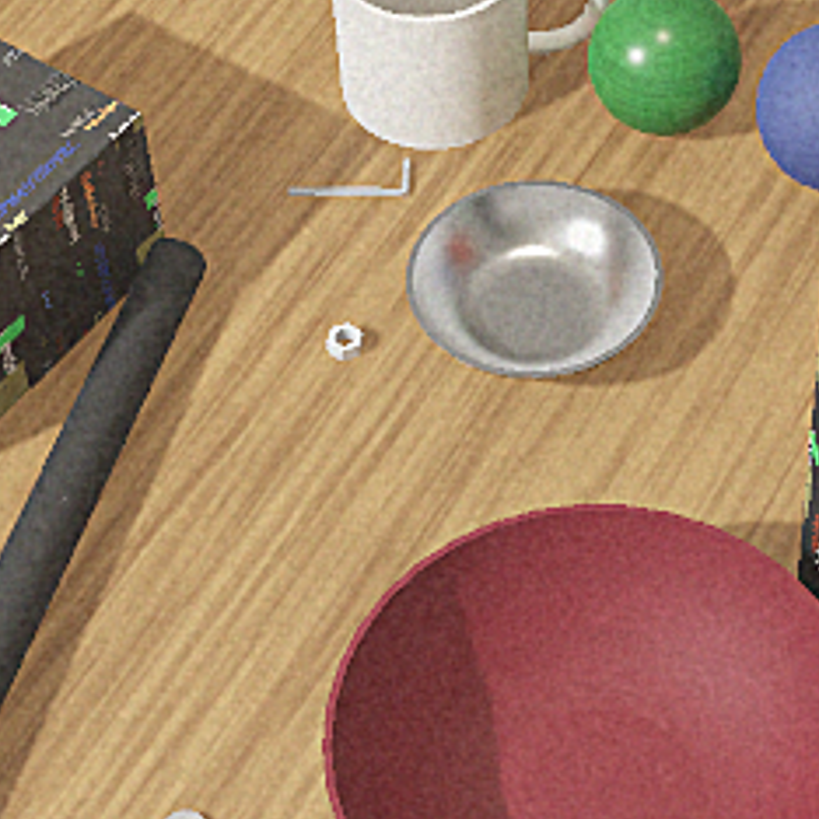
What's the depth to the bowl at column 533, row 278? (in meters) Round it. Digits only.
1.12

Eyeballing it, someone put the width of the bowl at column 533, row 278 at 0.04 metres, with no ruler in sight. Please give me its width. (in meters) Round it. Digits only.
0.1

